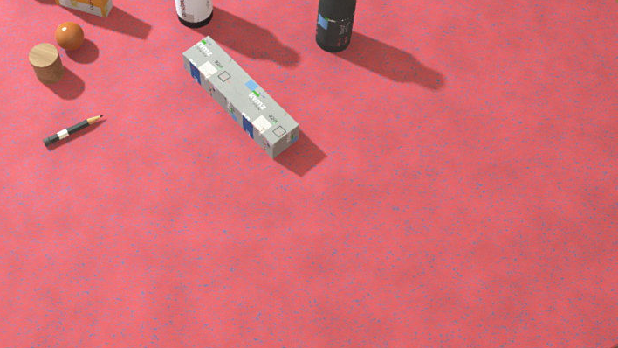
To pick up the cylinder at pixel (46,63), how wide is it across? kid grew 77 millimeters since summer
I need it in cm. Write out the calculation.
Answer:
Depth: about 110.9 cm
Endpoints: (33, 69), (59, 58)
Apparent size = sqrt((59 - 33)^2 + (69 - 58)^2) = 28 px
Focal length: about 830 px
True size = depth * apparent size / focal length = 110.9 * 28 / 830 = 3.7 cm
